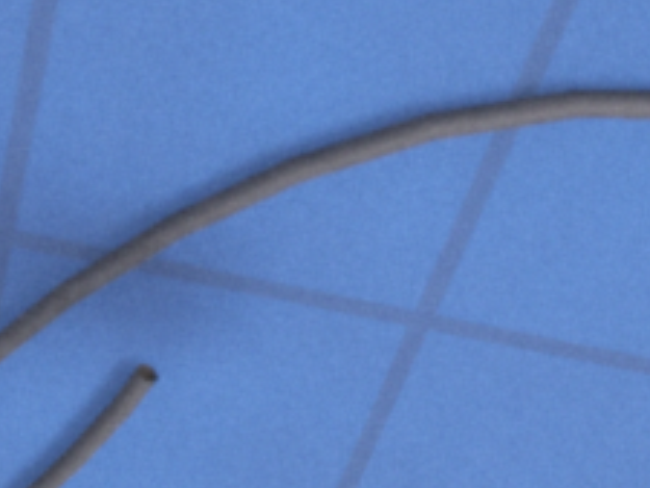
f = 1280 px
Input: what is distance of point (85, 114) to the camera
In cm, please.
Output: 14.2 cm
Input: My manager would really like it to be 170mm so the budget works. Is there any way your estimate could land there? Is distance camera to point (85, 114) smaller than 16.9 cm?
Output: yes
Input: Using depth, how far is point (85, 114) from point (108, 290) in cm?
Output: 2.6 cm
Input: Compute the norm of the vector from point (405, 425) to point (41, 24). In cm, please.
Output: 7.4 cm
